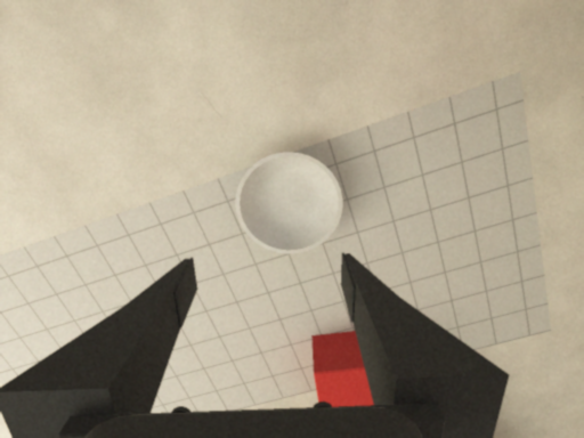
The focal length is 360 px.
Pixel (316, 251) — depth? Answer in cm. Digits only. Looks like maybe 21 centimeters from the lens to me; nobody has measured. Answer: 29.3
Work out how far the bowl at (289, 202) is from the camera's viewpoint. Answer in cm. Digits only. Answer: 27.4
